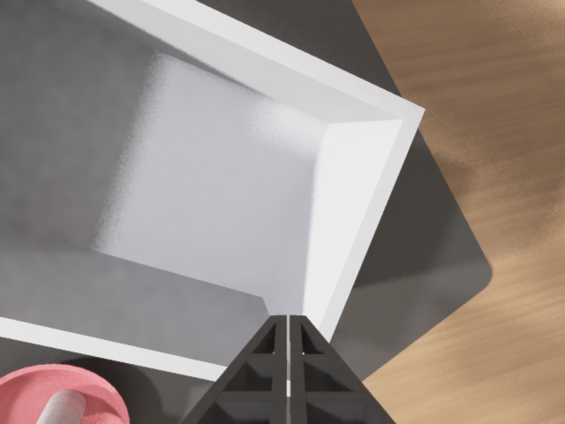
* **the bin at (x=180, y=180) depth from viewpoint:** 217mm.
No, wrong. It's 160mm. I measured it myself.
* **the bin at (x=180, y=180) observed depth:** 160mm.
